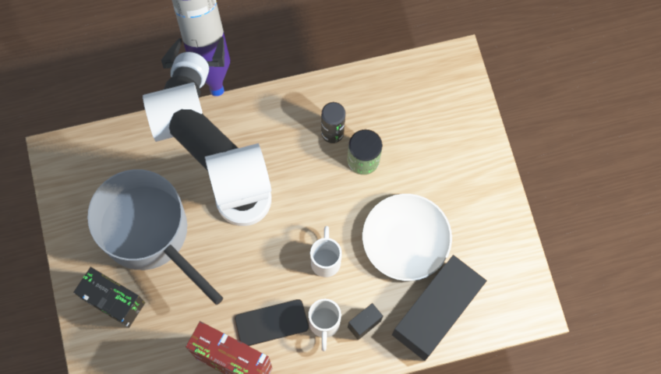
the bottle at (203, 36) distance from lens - 2.17 m
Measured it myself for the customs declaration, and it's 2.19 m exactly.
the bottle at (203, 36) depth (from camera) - 2.19 m
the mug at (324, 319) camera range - 2.28 m
